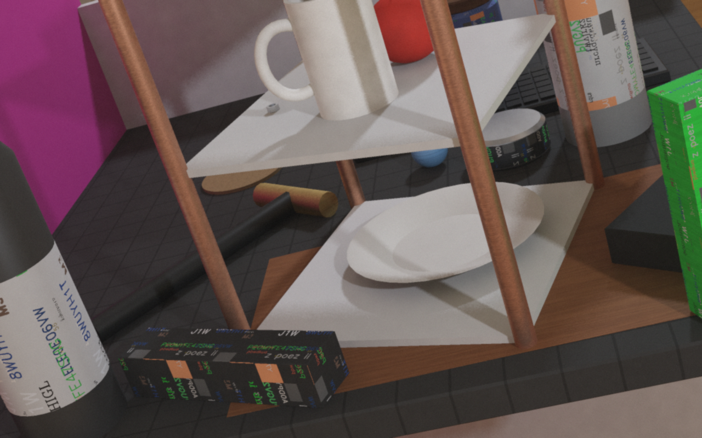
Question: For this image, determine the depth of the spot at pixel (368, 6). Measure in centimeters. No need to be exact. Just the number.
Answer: 85

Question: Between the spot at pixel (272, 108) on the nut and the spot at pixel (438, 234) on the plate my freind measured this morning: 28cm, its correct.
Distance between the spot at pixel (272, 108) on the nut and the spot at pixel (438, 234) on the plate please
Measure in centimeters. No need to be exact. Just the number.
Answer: 28

